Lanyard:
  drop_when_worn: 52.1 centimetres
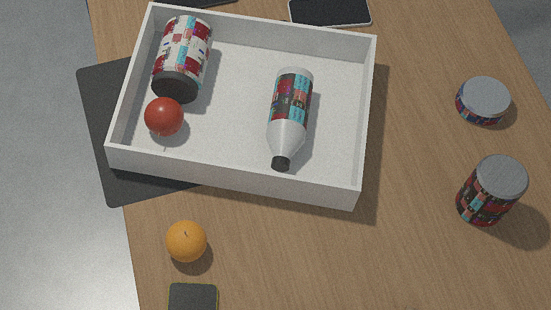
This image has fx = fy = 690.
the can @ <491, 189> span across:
7.3 centimetres.
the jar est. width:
8.5 centimetres.
